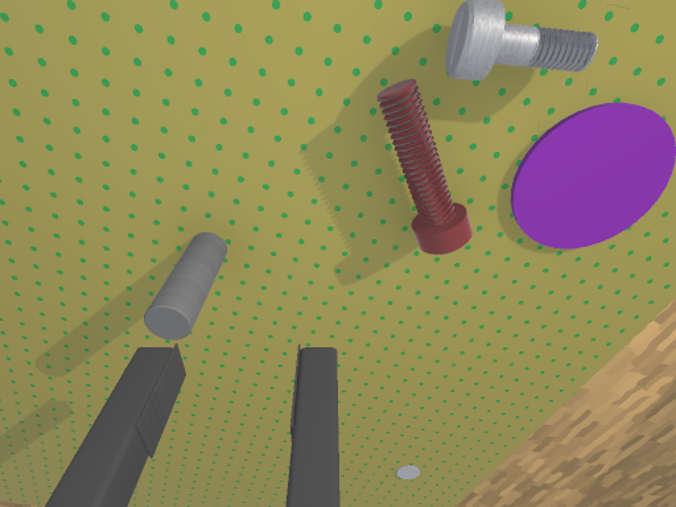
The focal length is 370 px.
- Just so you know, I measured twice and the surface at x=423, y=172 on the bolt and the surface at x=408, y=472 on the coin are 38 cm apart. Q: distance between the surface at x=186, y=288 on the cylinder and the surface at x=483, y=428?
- 34.6 cm
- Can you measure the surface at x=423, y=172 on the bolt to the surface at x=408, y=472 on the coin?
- 38 cm
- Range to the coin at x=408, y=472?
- 44 cm
